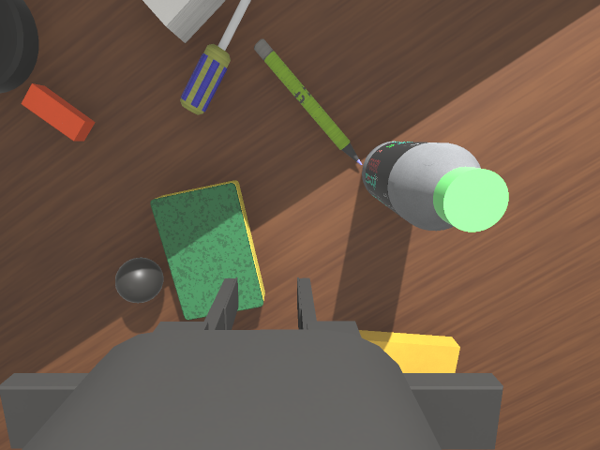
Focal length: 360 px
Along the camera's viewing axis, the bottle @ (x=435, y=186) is 187 millimeters out.
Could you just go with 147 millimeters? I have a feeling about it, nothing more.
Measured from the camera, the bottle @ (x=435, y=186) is 187 millimeters away.
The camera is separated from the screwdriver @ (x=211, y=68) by 271 millimeters.
